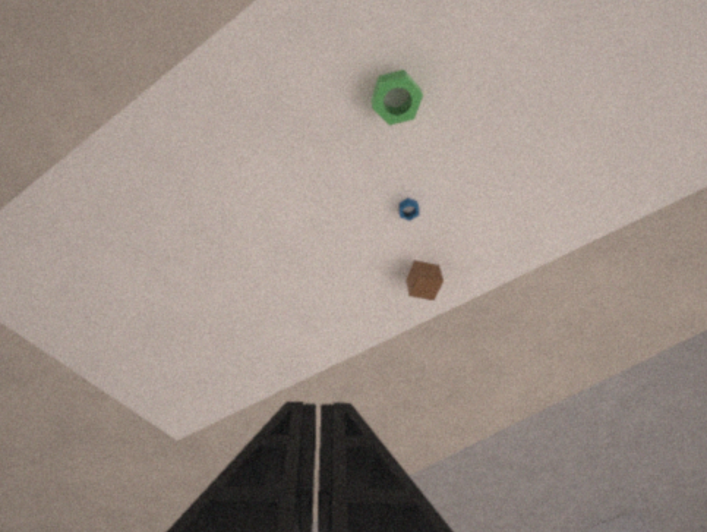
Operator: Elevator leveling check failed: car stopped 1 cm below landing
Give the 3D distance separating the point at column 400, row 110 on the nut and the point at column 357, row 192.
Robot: Just about 6.4 cm.
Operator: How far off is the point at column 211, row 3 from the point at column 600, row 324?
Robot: The distance is about 36.8 cm.
